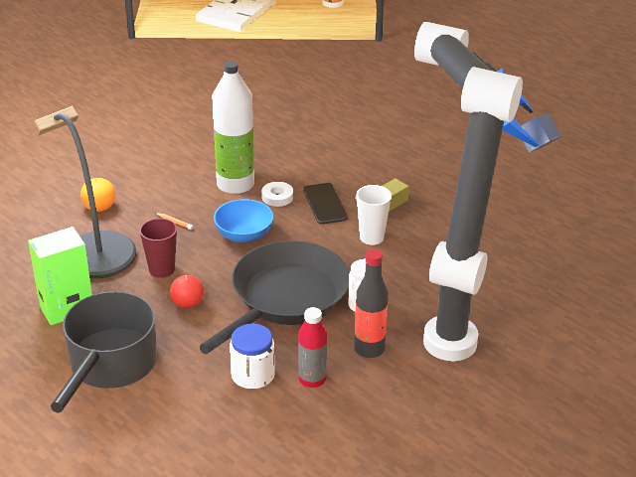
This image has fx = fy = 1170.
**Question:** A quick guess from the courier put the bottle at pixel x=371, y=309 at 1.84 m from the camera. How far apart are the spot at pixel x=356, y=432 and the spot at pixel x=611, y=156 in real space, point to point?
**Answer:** 1.11 m

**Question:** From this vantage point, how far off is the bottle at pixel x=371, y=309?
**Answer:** 2.17 m

